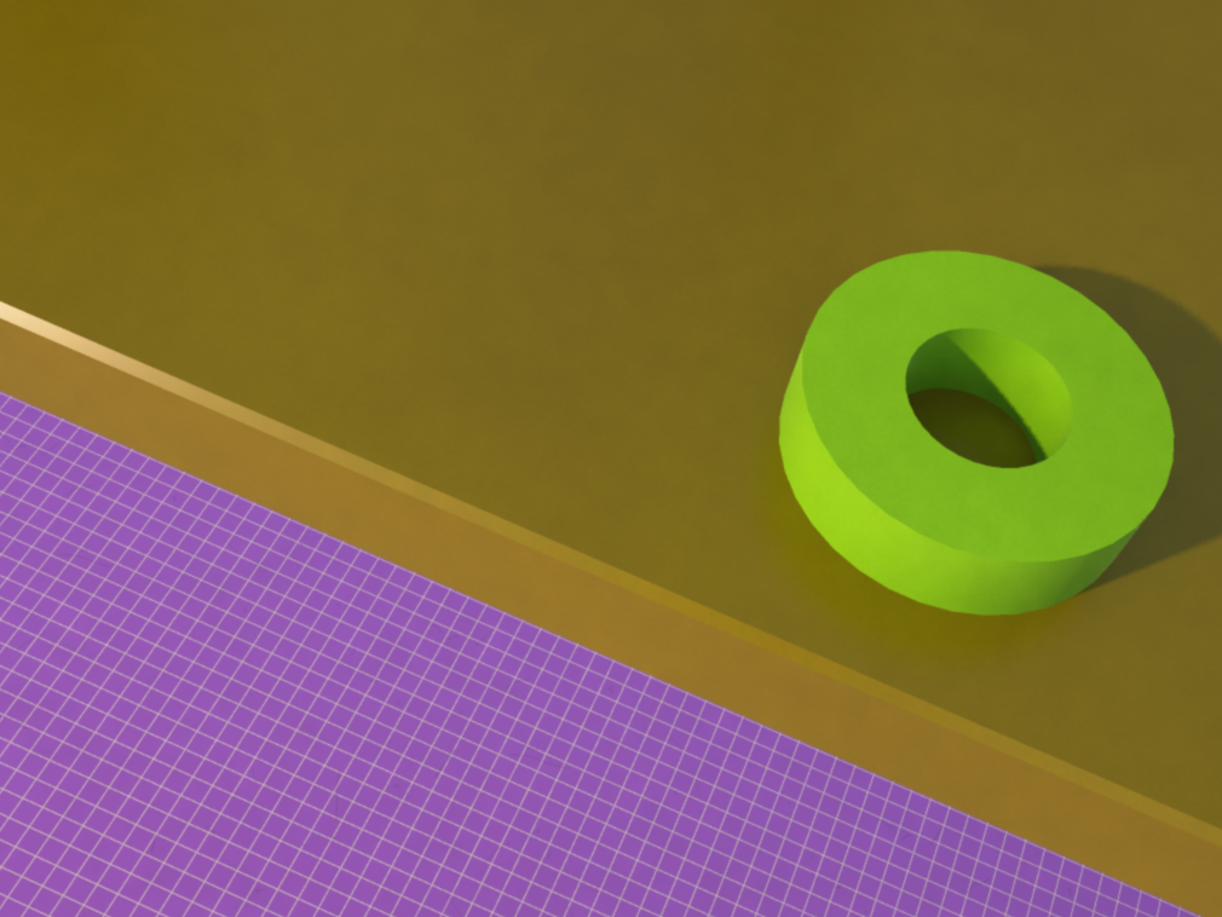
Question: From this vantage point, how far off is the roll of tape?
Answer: around 27.2 cm

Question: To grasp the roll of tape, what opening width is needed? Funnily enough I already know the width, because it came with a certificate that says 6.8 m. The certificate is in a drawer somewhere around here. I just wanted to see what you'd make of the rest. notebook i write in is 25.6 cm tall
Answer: I think there's been a mix-up: it looks like 6.8 cm, not 6.8 m.

